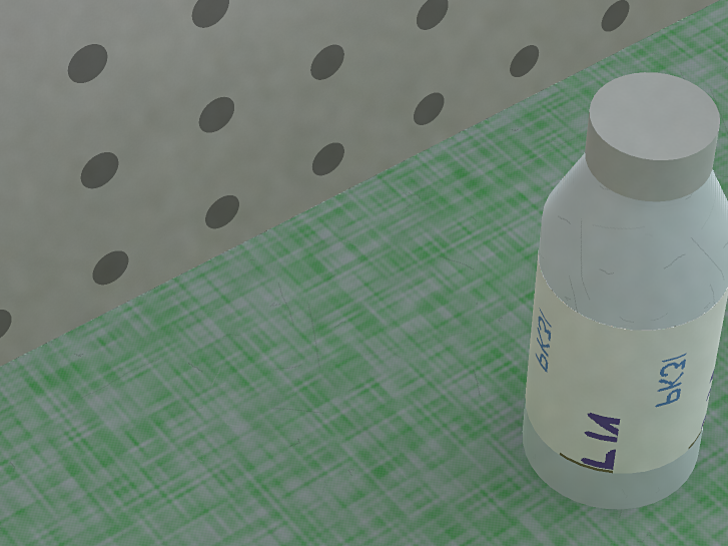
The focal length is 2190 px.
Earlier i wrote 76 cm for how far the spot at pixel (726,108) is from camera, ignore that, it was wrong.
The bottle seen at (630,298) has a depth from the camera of 50.9 cm.
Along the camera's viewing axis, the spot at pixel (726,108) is 67.4 cm out.
